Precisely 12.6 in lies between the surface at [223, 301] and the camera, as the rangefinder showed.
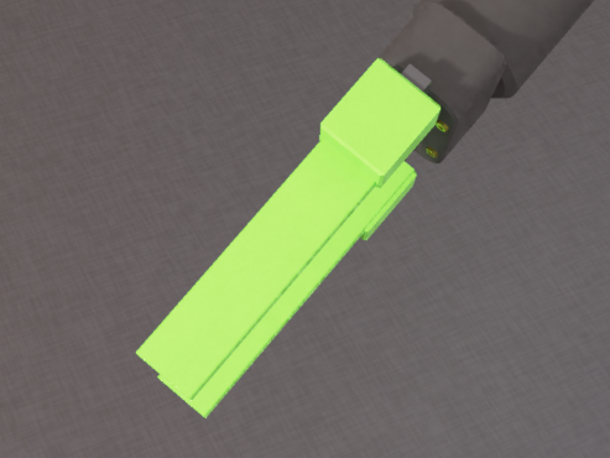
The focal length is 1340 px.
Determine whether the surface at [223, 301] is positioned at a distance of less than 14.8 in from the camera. yes
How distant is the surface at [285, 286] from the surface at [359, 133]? roughly 1.6 in
